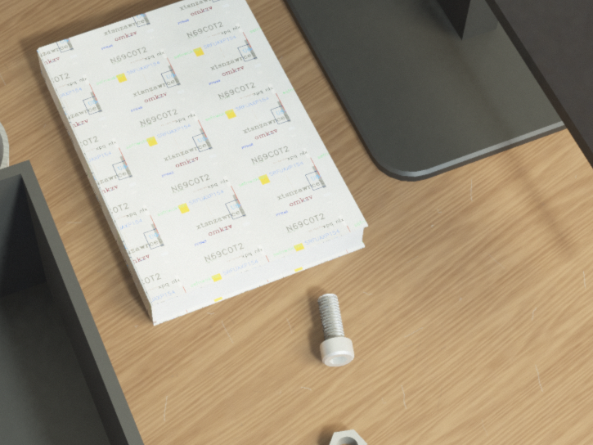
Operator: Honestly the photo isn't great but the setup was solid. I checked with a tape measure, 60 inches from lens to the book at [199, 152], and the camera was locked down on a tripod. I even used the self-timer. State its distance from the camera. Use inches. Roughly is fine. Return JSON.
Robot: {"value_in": 60}
